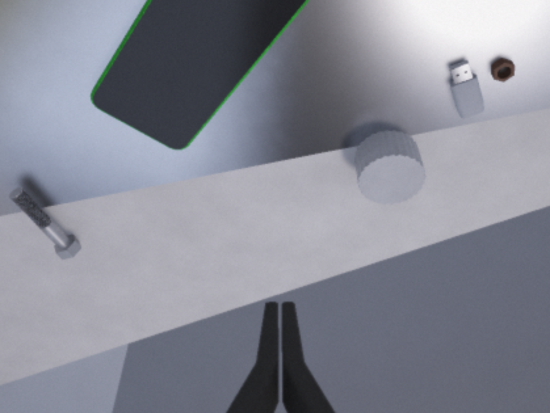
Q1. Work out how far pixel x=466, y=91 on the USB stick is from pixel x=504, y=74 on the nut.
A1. Roughly 0.026 m.

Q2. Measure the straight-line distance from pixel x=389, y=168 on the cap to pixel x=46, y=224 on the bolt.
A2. Straight line: 0.277 m.

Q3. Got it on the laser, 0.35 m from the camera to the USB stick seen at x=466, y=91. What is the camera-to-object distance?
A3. The camera is 0.35 m from the USB stick seen at x=466, y=91.

